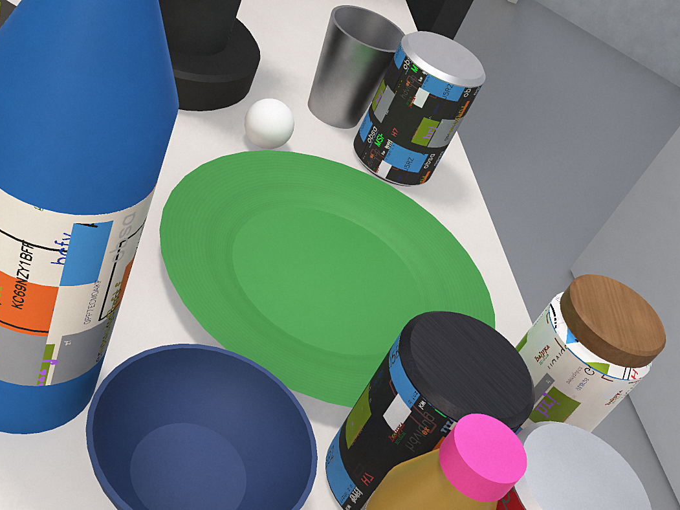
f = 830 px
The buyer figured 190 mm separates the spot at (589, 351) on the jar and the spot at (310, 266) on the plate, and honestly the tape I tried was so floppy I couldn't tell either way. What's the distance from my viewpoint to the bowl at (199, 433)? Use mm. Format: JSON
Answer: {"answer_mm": 449}
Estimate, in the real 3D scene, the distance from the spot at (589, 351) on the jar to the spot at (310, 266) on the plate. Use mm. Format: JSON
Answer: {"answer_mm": 199}
